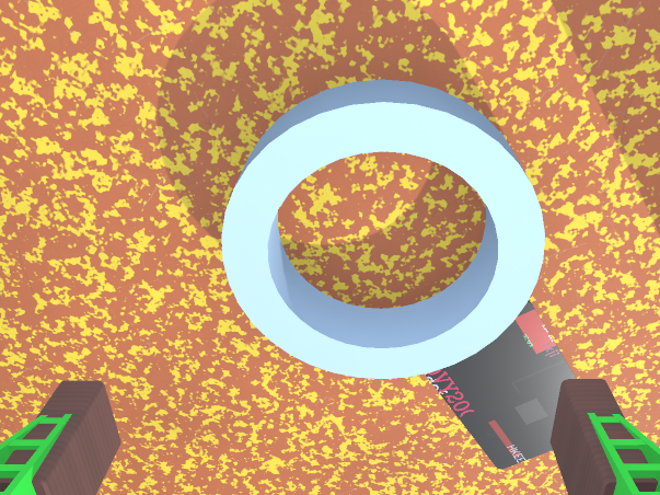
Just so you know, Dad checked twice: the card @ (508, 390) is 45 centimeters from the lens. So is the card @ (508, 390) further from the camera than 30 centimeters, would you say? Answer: Yes
